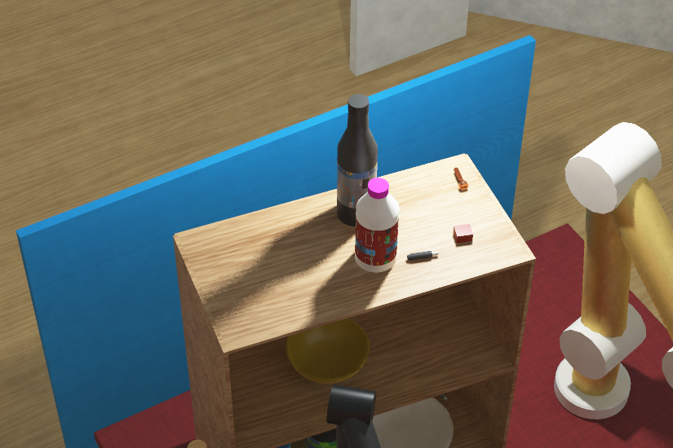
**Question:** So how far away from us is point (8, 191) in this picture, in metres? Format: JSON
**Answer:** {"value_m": 4.03}

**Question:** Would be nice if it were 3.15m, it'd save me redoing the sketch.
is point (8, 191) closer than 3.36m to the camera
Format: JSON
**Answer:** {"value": false}

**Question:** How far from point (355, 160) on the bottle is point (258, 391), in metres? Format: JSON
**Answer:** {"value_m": 0.45}

